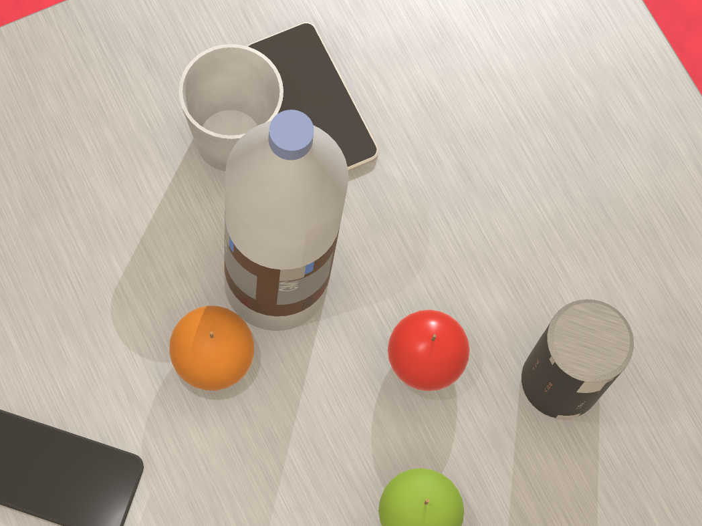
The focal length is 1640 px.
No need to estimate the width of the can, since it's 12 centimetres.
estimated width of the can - 12 centimetres.
